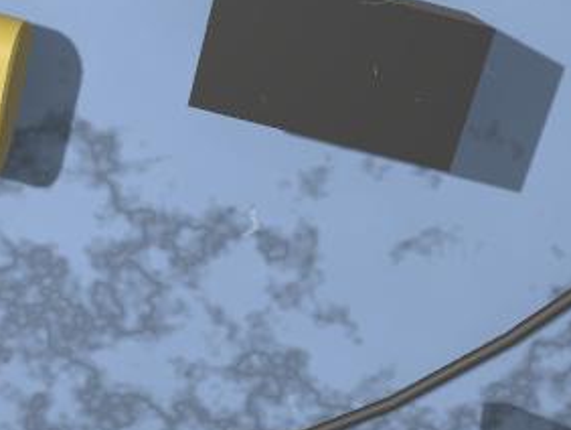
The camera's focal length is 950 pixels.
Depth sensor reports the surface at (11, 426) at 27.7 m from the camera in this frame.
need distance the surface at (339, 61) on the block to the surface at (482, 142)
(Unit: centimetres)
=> 5.8 cm
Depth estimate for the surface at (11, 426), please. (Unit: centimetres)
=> I think there's been a mix-up: it looks like 27.7 cm, not 27.7 m.
